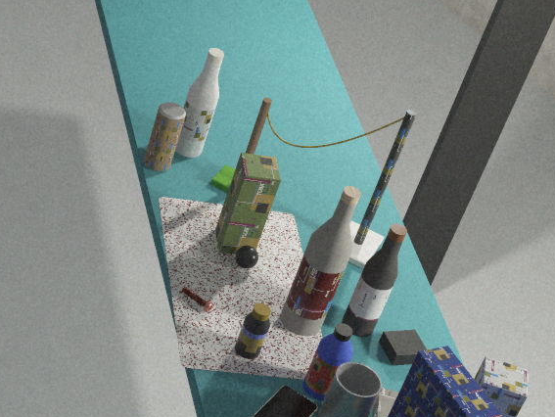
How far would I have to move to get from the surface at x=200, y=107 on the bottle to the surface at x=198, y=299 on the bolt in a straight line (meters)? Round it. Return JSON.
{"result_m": 0.4}

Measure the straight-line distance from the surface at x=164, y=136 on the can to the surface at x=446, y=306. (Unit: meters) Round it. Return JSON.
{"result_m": 1.7}

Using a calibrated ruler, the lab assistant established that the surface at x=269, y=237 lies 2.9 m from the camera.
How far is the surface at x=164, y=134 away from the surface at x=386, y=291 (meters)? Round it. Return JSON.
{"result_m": 0.5}

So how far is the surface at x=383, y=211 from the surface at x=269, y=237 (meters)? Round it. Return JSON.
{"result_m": 0.3}

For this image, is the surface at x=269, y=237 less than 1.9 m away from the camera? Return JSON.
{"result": false}

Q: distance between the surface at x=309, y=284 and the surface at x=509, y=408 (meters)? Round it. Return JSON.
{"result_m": 0.4}

